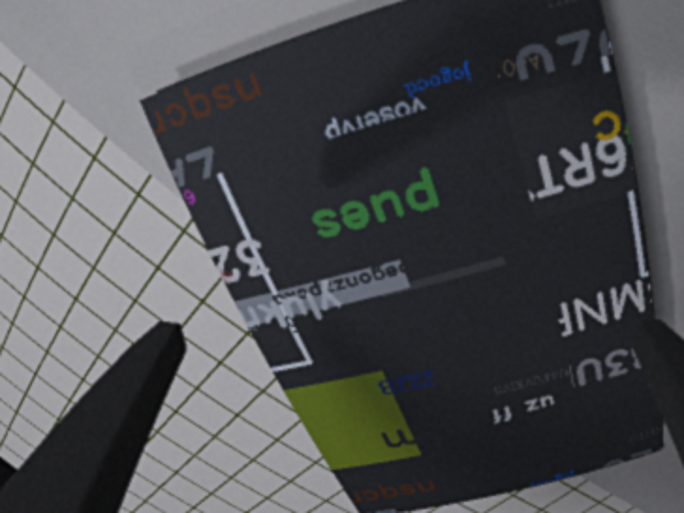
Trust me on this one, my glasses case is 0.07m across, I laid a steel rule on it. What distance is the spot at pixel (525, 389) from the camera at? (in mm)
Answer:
190
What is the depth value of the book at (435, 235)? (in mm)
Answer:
165
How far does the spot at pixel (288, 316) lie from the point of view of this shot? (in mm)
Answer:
186
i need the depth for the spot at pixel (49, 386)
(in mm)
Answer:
245
